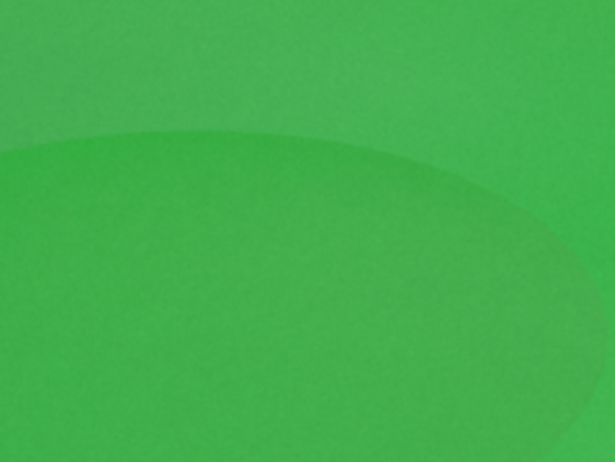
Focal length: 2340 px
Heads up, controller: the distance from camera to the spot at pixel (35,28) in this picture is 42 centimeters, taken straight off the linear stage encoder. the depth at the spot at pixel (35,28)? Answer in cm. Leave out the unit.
42
